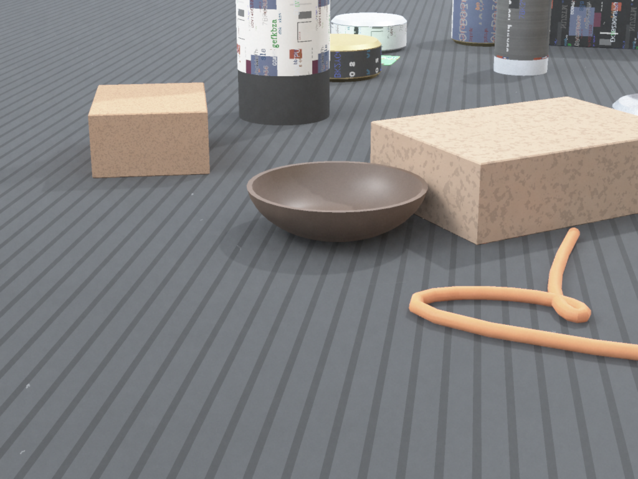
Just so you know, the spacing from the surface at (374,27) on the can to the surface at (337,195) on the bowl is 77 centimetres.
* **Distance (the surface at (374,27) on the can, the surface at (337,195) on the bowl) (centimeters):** 77
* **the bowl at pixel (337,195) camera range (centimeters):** 91
